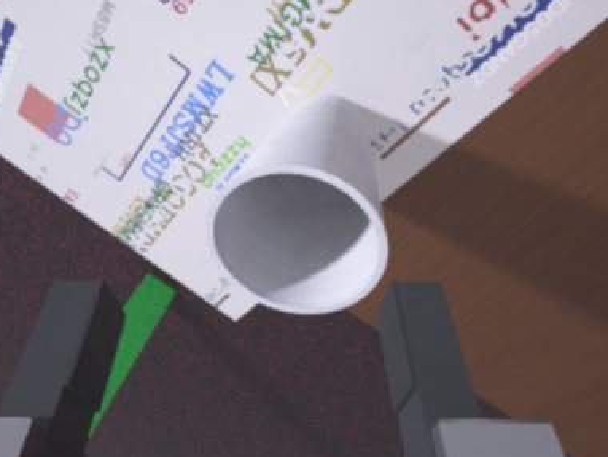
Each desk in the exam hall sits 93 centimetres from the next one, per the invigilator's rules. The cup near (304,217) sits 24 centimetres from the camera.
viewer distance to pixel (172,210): 32.8 centimetres.
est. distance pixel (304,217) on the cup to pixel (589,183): 17.8 centimetres.
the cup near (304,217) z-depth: 24 centimetres.
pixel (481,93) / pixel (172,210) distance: 23.5 centimetres.
